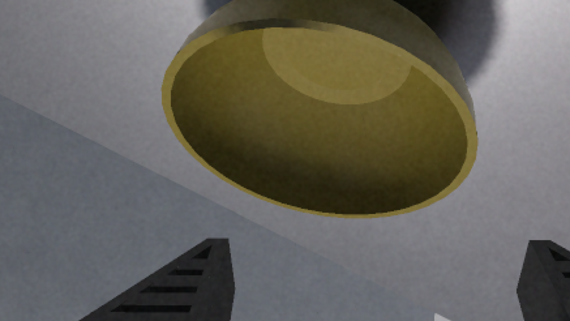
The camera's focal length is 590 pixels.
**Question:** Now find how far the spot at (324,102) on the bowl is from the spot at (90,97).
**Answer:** About 11.2 cm.

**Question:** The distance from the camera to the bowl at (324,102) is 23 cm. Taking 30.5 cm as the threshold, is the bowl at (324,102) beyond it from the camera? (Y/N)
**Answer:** N.

